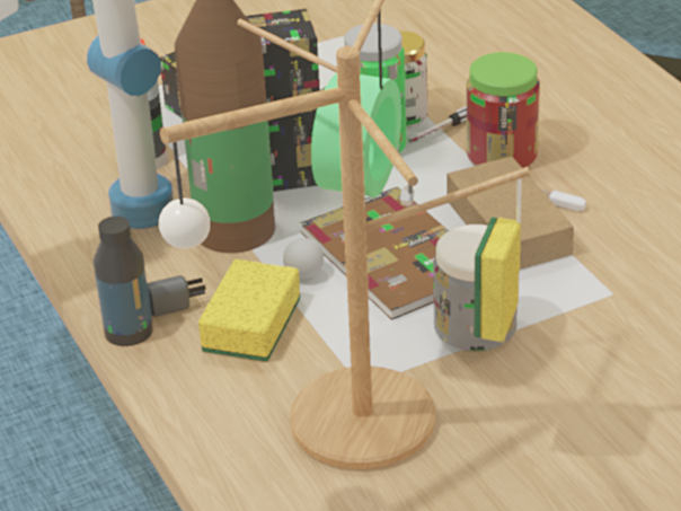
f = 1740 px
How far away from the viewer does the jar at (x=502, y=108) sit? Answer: Relative to the camera, the jar at (x=502, y=108) sits at a depth of 1.93 meters.
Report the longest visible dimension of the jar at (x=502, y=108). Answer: The overall length of the jar at (x=502, y=108) works out to 0.12 meters.
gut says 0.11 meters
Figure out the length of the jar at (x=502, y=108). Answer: The longest visible dimension of the jar at (x=502, y=108) is 0.12 meters.
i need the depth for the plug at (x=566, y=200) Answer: The range from the camera to the plug at (x=566, y=200) is 1.92 meters.
